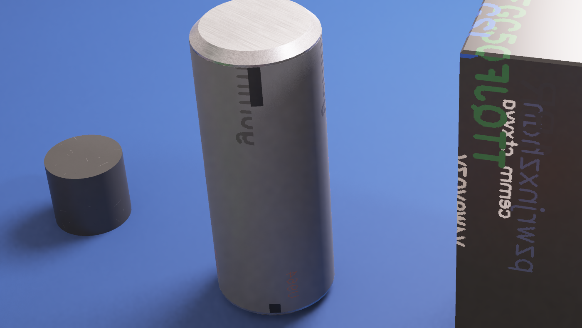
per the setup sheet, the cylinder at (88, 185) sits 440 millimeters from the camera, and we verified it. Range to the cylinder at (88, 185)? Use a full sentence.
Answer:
The camera sees the cylinder at (88, 185) at a depth of 440 millimeters.
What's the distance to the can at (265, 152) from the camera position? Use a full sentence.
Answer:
Along the camera's viewing axis, the can at (265, 152) is 372 millimeters out.
